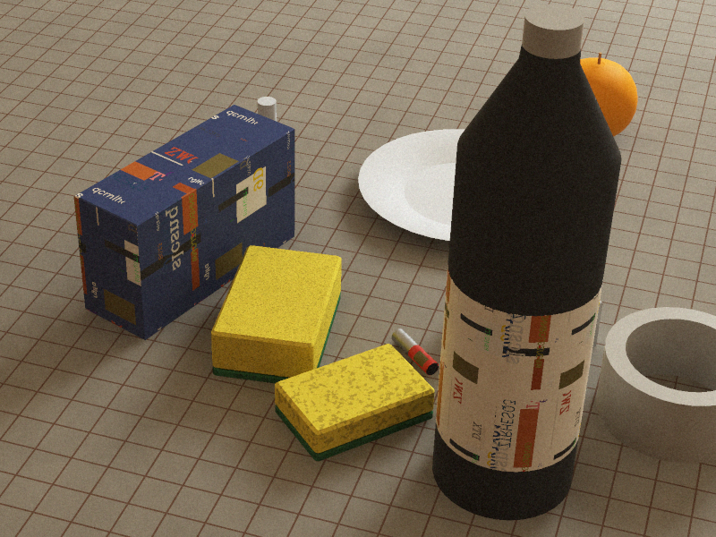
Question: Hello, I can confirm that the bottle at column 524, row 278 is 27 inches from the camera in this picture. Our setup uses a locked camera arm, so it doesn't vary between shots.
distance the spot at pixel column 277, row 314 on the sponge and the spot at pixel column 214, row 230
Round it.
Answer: 3 inches.

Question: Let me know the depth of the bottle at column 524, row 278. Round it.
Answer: 27 inches.

